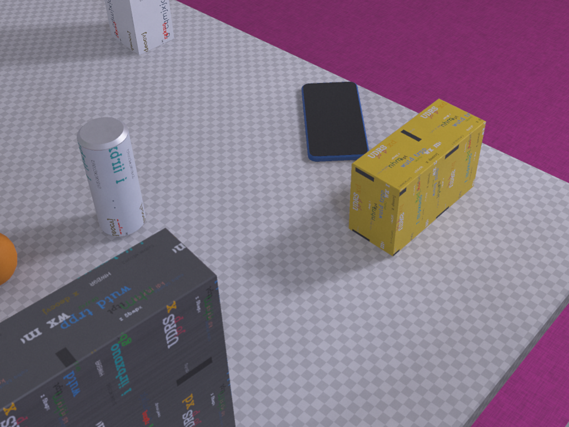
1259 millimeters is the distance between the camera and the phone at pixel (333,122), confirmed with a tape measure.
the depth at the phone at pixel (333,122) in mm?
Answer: 1259 millimeters from the camera.
